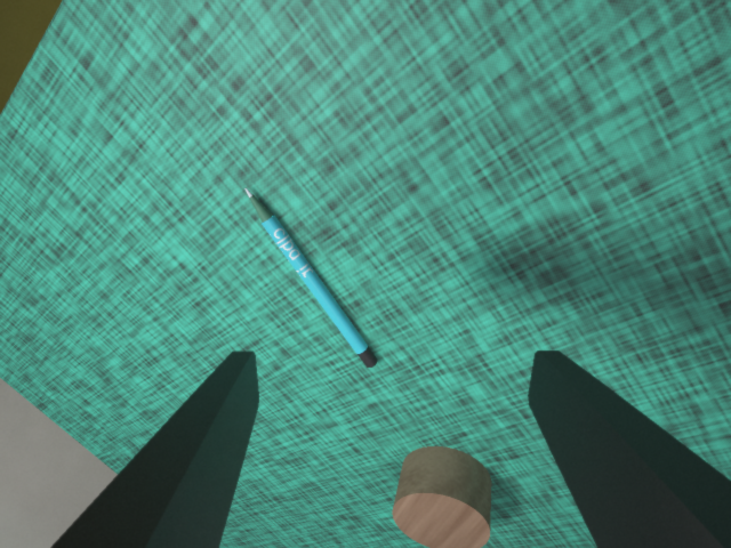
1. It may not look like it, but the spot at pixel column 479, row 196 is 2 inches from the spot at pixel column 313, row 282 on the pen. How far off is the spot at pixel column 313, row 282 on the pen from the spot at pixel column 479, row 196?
2 inches.
